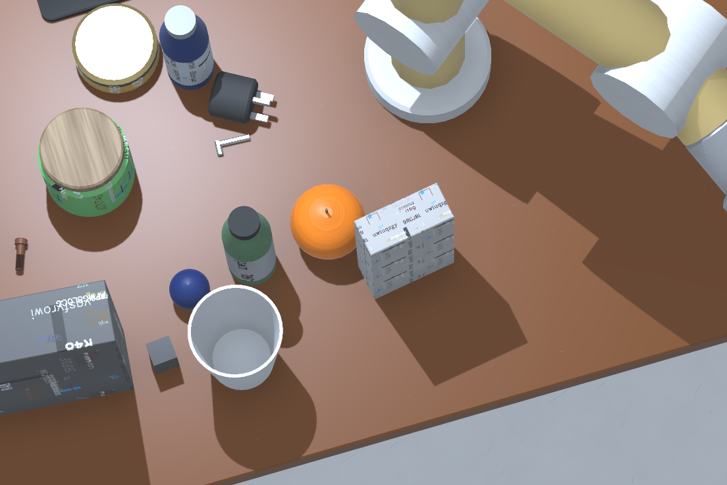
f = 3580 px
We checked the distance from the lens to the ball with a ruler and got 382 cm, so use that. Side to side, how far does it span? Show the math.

Distance = 382.0 cm (given)
Opposite edges: (174, 302), (202, 273)
Size in the image = √((202 - 174)² + (302 - 273)²) = 40 px
Real size = distance · size in the image / focal length = 382.0 · 40 / 3580 = 4.3 cm
